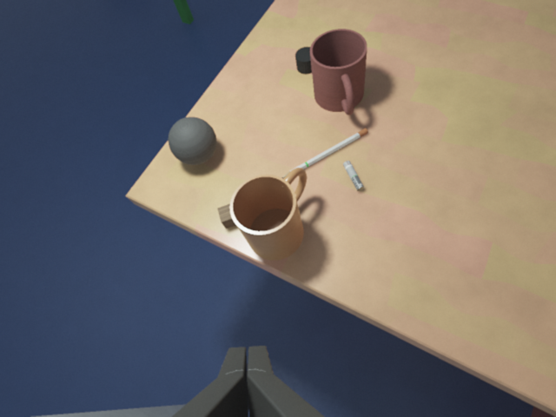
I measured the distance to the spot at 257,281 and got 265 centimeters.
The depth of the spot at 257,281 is 265 centimeters.
